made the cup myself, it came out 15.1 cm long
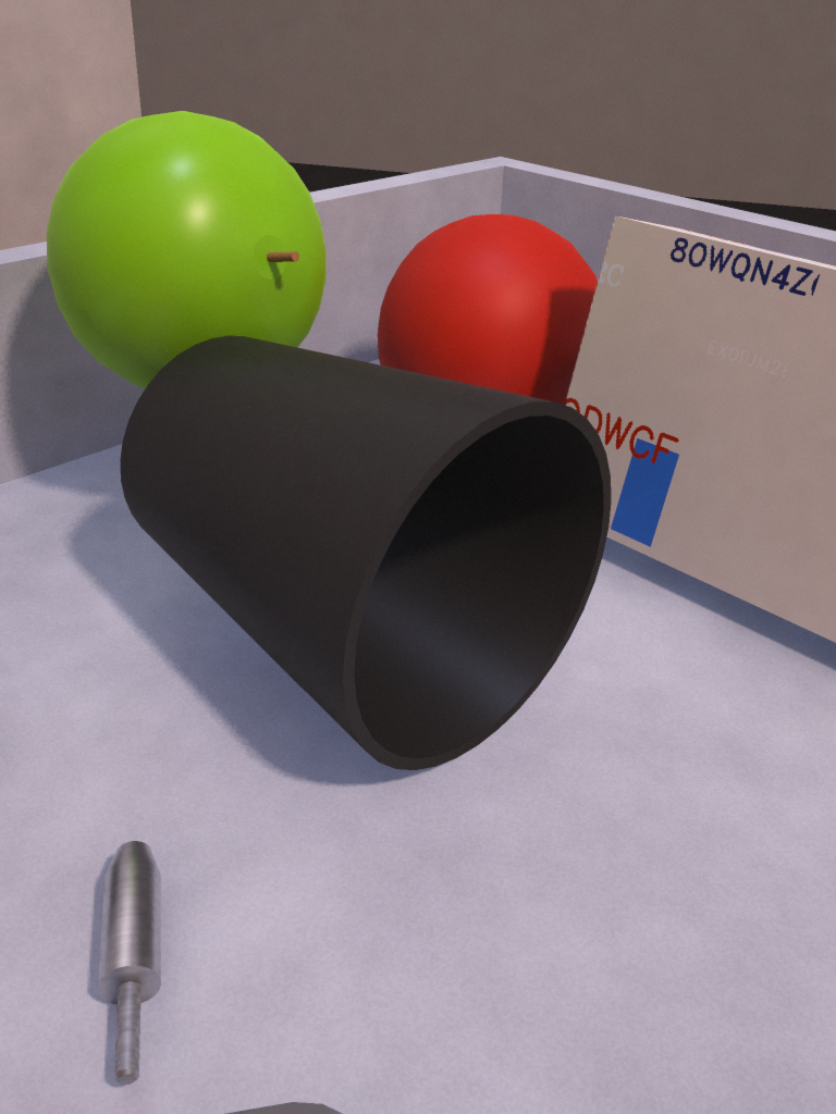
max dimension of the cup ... 15.1 cm
